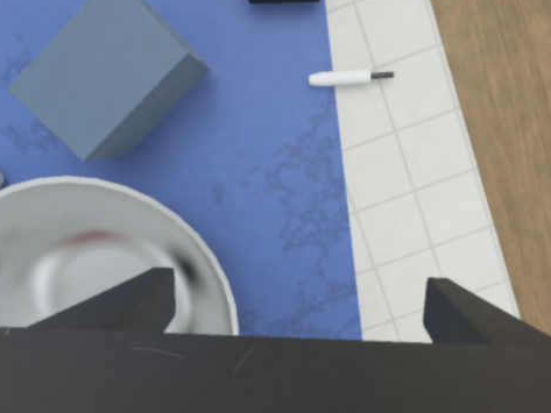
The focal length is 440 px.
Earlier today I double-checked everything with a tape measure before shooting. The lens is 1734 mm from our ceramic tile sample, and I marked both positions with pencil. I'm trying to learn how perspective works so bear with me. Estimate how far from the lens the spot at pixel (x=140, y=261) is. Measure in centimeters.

27.3 centimeters

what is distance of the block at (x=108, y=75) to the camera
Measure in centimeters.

20.4 centimeters

